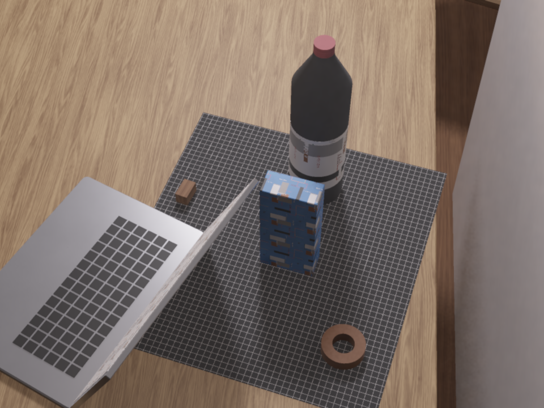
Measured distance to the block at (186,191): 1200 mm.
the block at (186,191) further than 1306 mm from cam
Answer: no
